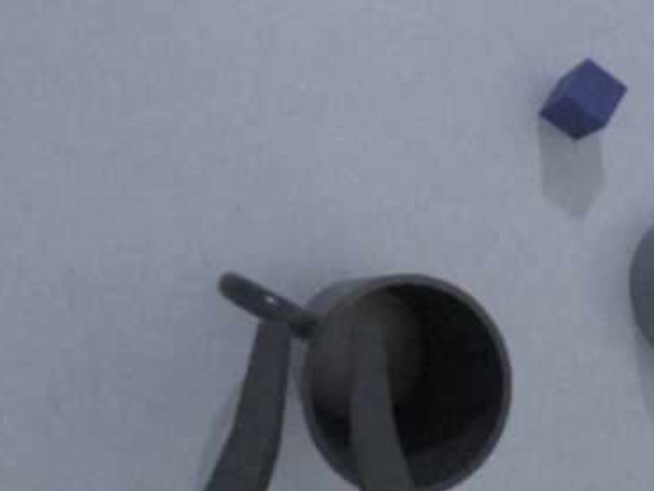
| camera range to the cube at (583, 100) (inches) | 10 |
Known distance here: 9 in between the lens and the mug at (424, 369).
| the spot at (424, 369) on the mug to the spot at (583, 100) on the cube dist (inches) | 6 |
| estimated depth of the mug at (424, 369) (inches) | 9 |
